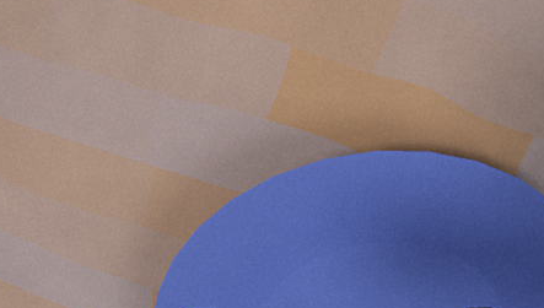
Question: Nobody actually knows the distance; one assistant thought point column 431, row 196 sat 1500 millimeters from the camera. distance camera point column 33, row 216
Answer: approx. 262 millimeters

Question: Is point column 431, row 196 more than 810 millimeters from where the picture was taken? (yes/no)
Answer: no

